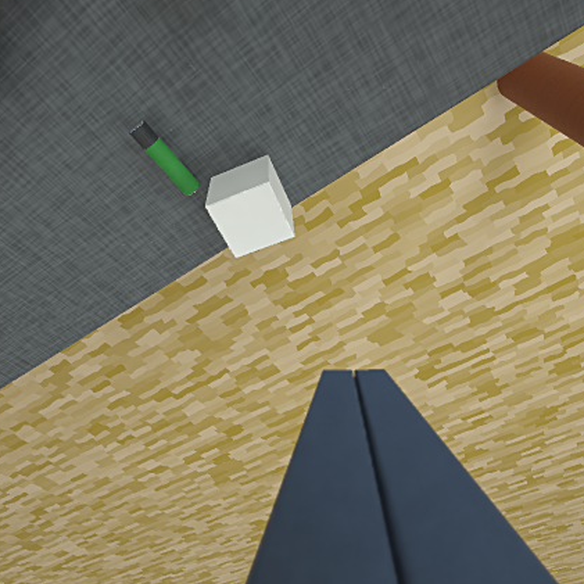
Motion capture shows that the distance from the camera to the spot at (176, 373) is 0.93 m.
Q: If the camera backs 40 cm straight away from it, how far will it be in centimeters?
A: 133 cm
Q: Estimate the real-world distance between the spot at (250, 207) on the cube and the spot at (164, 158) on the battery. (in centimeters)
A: 3.9 cm
